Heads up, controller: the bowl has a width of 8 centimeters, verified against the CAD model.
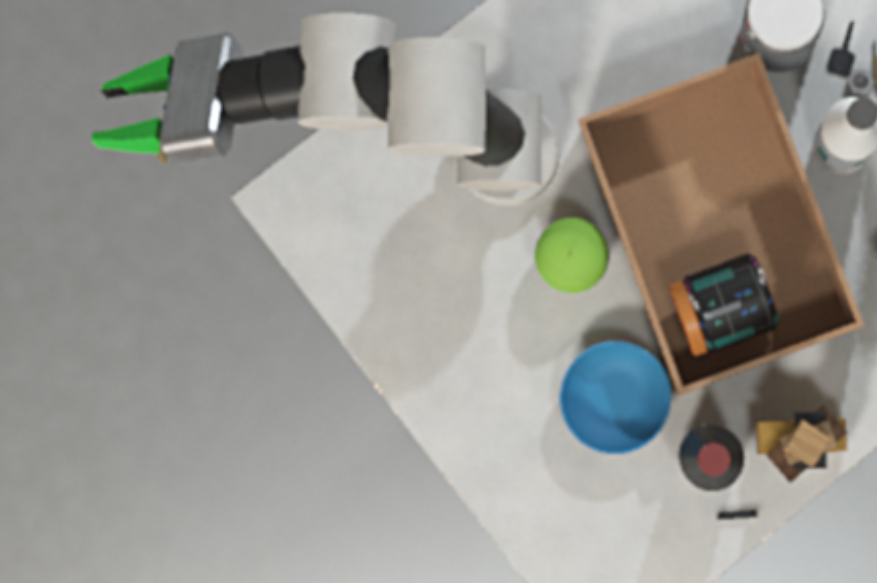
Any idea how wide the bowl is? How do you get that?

True size = 8.0 cm, as given
No estimate is needed, so the answer is 8.0 cm.
